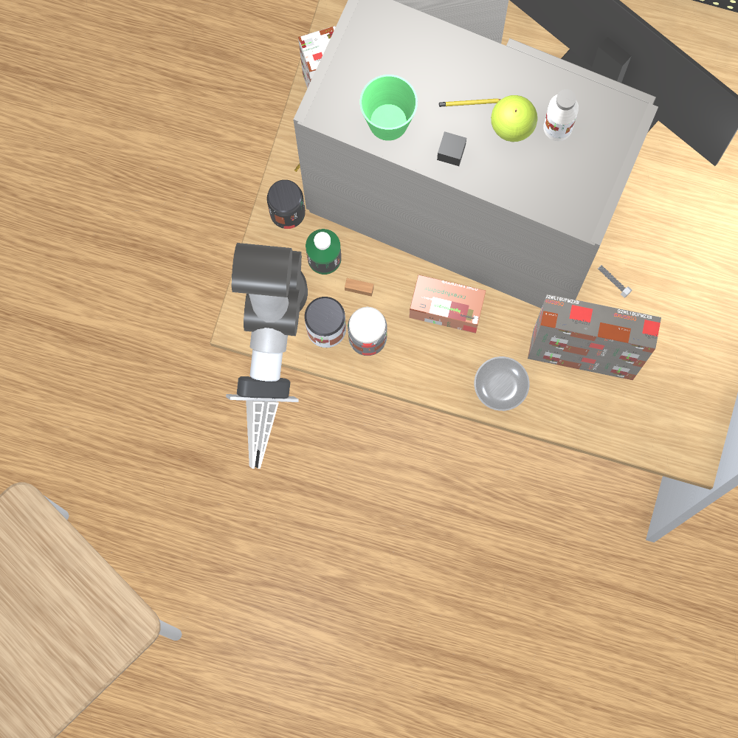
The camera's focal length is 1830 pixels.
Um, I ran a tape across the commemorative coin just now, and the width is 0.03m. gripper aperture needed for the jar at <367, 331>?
About 0.07m.
